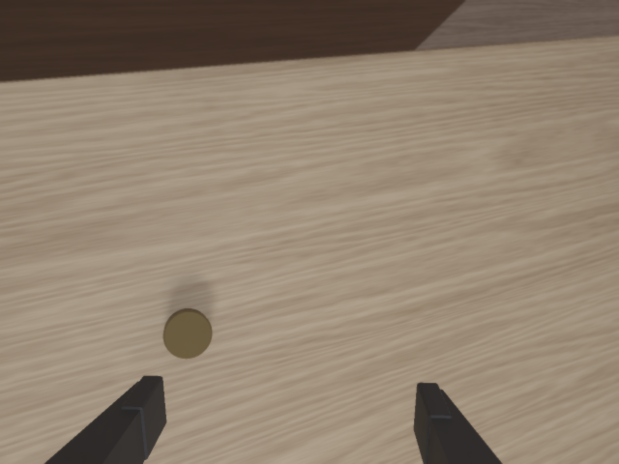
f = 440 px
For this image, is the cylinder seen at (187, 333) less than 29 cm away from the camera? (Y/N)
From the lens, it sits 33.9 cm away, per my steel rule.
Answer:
N.
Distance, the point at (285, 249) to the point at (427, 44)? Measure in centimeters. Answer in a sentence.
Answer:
The point at (285, 249) and the point at (427, 44) are 175.2 cm apart.
